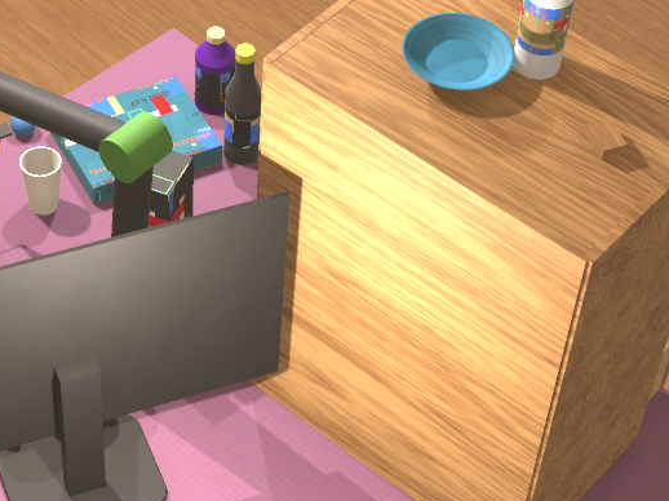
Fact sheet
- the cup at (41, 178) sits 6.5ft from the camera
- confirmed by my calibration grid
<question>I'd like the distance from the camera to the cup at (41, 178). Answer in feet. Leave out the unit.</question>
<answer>6.5</answer>
